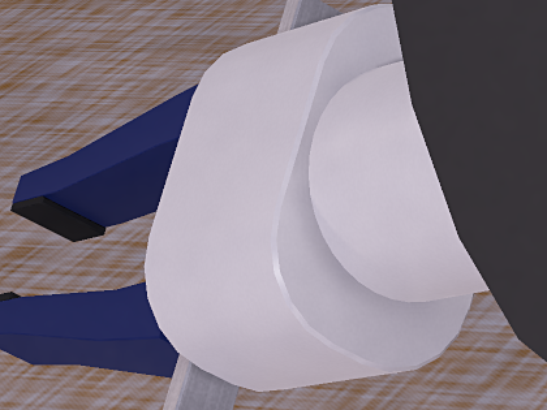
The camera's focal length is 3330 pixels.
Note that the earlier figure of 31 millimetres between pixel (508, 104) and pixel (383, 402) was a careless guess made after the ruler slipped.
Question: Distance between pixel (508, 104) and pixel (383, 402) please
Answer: 1127 millimetres.

